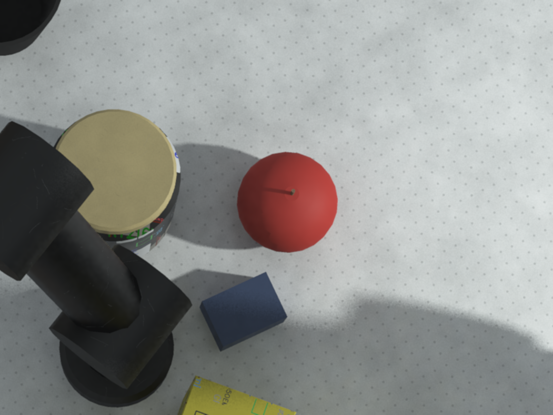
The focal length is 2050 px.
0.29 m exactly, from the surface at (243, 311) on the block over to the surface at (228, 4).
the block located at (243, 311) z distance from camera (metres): 1.78
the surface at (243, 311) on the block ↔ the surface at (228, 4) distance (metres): 0.29
